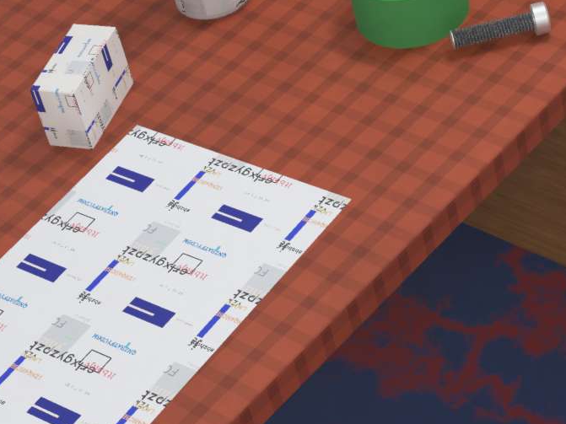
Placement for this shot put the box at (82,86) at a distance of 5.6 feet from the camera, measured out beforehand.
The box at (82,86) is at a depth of 5.6 feet.
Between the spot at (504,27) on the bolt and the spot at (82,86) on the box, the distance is 1.2 feet.
